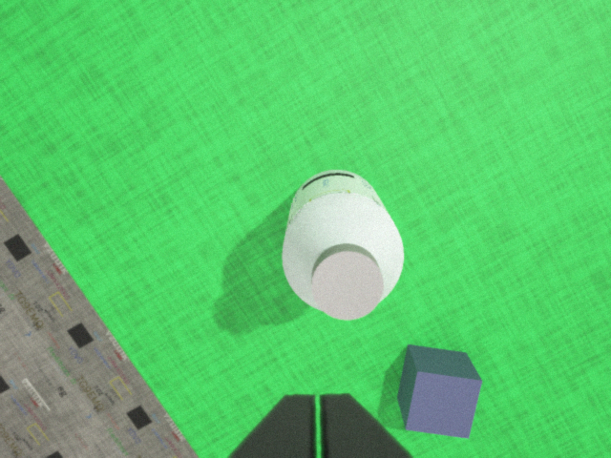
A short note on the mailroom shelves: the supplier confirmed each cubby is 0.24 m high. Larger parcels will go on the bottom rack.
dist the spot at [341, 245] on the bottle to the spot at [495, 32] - 0.19 m
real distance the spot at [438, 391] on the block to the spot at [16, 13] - 0.34 m
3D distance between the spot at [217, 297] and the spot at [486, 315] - 0.18 m
